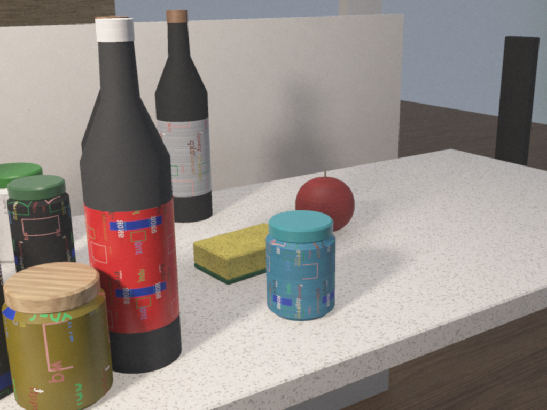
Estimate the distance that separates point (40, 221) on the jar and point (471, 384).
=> 141.8 cm.
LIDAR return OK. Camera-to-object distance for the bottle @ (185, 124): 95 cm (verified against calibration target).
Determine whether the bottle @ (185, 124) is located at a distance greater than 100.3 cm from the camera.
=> No.
